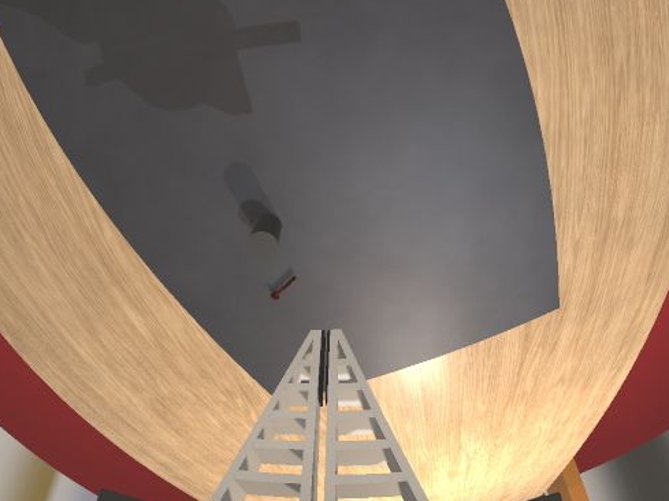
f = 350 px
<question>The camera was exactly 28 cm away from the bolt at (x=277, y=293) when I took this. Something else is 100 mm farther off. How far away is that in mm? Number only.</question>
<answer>380</answer>
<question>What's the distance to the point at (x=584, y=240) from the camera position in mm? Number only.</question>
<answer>262</answer>
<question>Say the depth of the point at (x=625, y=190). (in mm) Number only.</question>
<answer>233</answer>
